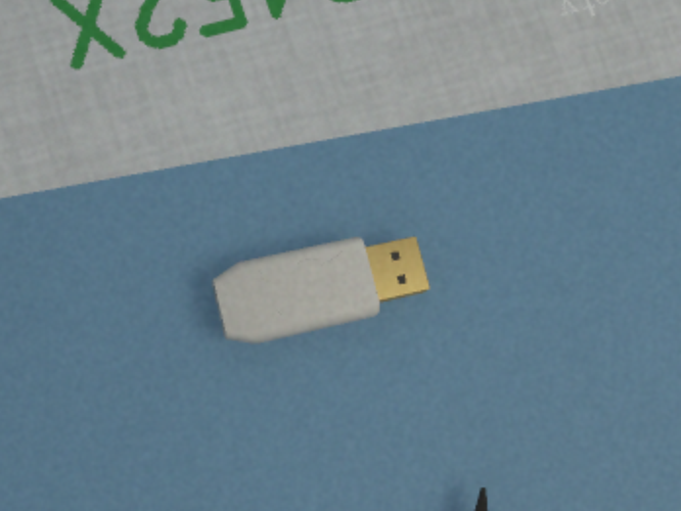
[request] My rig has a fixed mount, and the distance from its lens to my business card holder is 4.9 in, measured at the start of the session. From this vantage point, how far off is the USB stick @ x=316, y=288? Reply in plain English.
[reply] 8.9 in, roughly.
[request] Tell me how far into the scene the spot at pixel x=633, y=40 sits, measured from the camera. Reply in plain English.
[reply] I'd say 10.2 in.
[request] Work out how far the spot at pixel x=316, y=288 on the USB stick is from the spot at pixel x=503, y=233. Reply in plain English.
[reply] My estimate is 1.9 in.
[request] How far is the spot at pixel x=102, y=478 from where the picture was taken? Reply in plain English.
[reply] Depth: 8.6 in.
